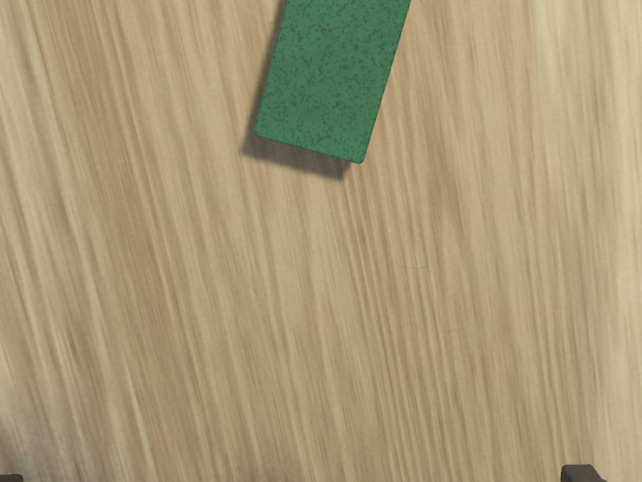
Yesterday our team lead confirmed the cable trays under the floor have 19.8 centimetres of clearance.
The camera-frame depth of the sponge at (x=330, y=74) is 37.4 centimetres.
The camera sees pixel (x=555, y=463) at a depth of 47.8 centimetres.
